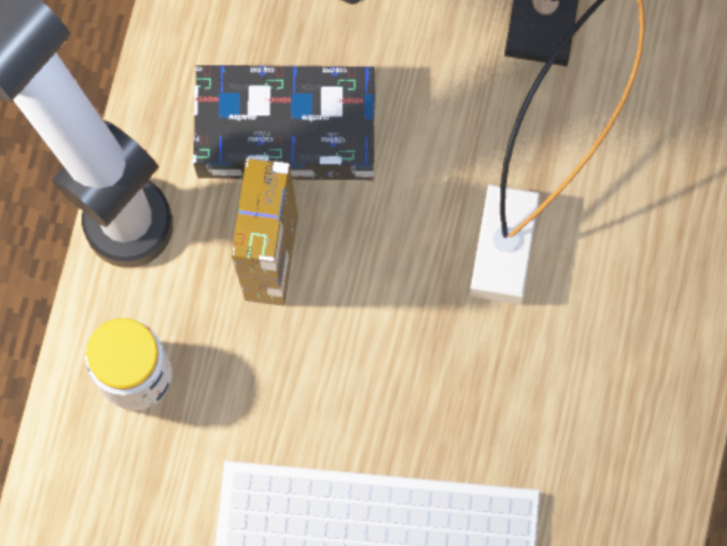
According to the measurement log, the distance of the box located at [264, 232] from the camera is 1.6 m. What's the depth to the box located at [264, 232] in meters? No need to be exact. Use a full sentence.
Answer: The range from the camera to the box located at [264, 232] is 1.6 m.
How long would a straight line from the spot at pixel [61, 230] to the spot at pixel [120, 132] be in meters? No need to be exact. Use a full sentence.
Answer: A straight line from the spot at pixel [61, 230] to the spot at pixel [120, 132] would be 0.8 m long.
